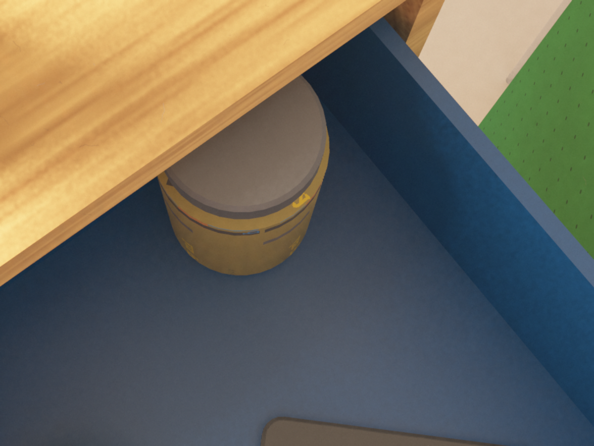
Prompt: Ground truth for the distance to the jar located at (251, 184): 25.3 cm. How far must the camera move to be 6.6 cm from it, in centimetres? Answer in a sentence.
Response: Going by the figure you gave, it's 18.7 cm.

